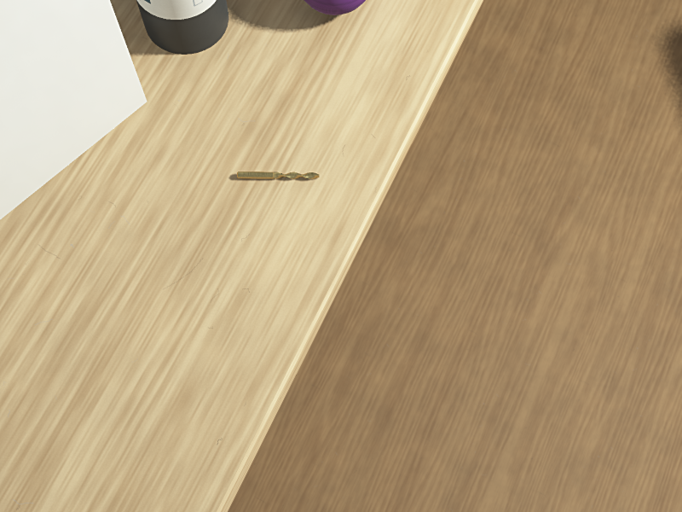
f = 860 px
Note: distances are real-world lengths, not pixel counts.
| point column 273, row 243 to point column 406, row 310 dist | 88.7 centimetres |
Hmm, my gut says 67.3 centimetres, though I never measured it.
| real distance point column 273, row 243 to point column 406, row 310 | 88.7 centimetres |
